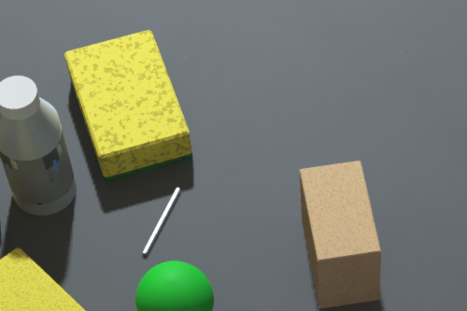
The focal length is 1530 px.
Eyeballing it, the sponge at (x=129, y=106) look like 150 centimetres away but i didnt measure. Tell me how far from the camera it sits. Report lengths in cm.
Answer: Somewhere near 119.1 centimetres.
